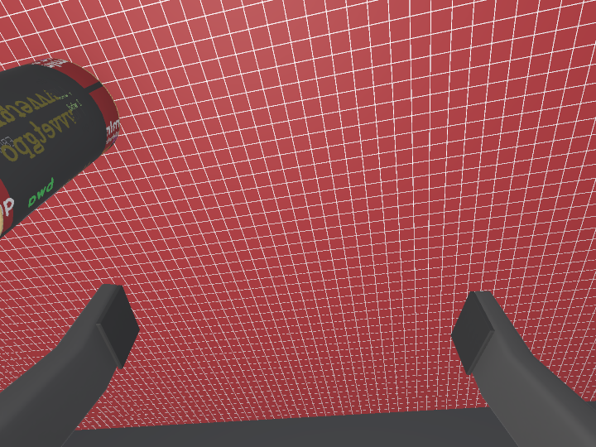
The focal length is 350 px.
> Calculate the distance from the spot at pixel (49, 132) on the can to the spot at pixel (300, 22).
151mm.
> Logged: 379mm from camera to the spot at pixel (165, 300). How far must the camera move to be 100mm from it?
279mm.
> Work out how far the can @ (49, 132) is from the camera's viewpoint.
193mm.
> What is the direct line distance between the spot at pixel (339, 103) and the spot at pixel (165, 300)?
272mm.
